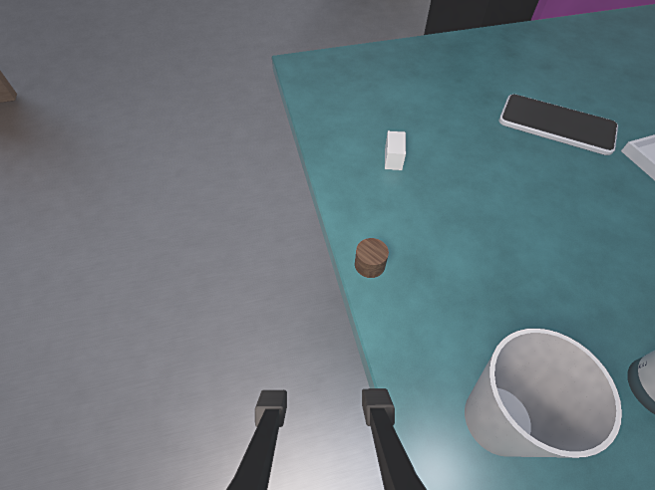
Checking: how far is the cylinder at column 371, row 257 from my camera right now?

40 cm.

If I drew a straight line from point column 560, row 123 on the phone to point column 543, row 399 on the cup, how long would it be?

39.6 cm.

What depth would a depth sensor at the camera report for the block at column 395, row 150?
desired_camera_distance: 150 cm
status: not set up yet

48.7 cm.

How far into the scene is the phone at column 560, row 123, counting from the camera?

54.7 cm.

